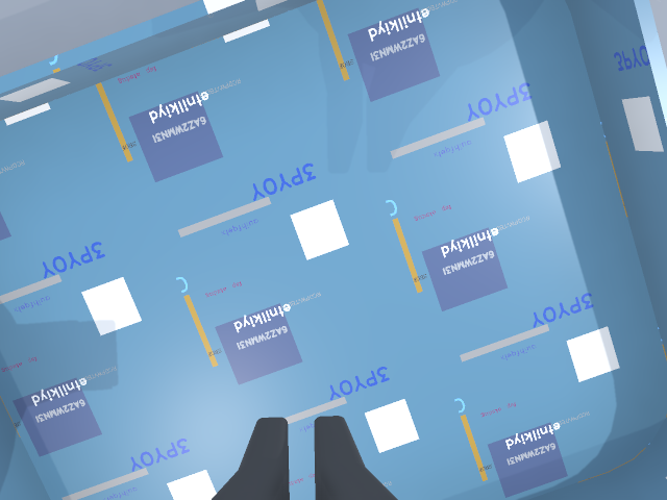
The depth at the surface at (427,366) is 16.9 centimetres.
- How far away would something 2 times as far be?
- That comes to 33.8 centimetres.
